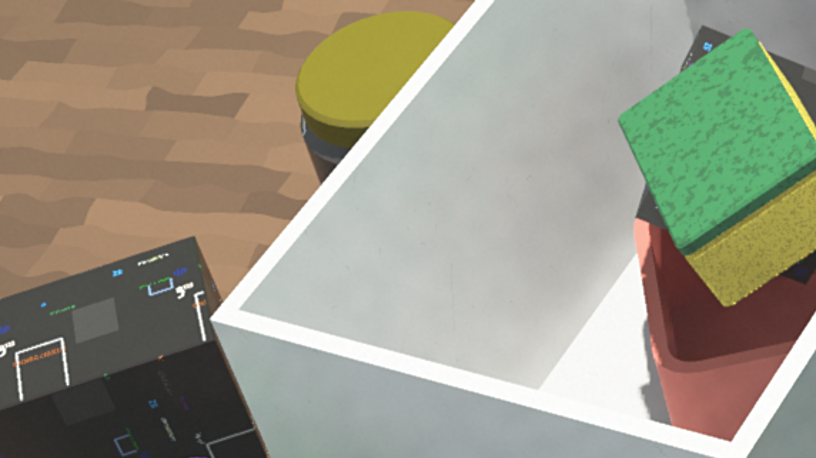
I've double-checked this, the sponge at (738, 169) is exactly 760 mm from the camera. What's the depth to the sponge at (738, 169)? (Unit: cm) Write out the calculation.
Distance from the camera = 76.0 cm, as given
There's nothing to calculate: the depth is 76.0 cm.
